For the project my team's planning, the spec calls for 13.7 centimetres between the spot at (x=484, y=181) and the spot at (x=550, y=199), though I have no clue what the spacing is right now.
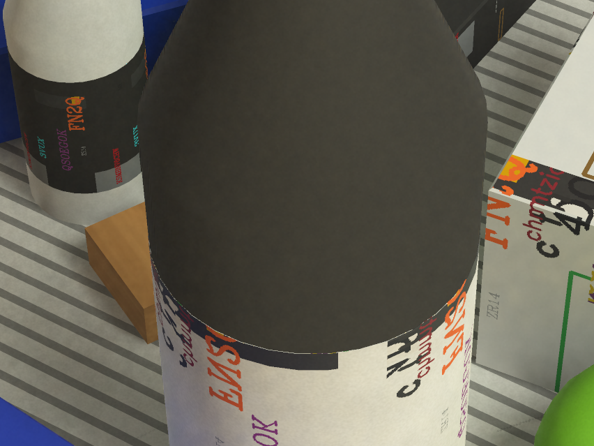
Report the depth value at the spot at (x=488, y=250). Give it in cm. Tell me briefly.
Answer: Estimated at 60.9 cm.
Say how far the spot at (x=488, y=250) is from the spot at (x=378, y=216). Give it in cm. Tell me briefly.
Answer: Roughly 18 cm in a straight line.
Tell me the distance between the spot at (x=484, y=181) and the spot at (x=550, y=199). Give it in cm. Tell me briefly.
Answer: Around 11.4 cm.
